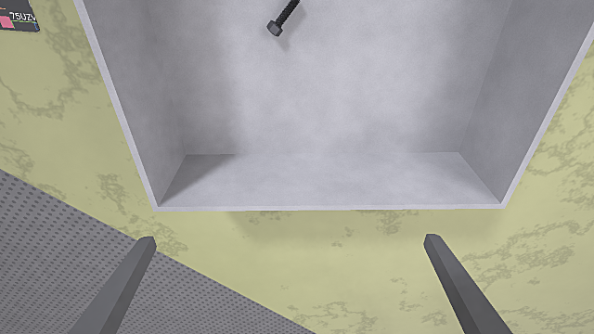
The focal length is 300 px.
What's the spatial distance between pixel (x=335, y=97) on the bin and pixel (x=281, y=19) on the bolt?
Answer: about 7.4 cm
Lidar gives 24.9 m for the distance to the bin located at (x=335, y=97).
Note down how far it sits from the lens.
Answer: That 24.9 m doesn't fit this picture. I'd estimate 24.9 cm.
